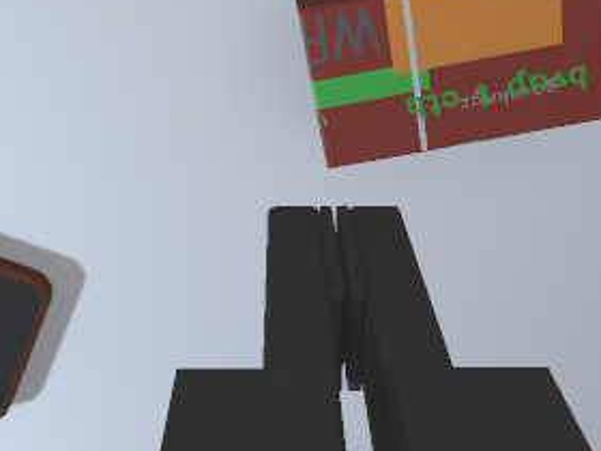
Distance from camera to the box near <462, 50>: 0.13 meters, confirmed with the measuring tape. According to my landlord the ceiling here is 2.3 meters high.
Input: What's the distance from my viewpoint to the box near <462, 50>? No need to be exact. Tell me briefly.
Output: That's 0.13 meters.
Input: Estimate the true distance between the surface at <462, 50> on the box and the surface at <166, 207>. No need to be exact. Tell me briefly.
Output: Straight line: 0.08 meters.
